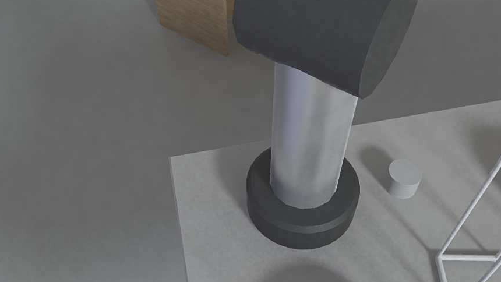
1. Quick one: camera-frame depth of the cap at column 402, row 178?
412 millimetres
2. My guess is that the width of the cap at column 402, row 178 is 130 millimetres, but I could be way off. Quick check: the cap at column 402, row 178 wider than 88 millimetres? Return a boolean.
False
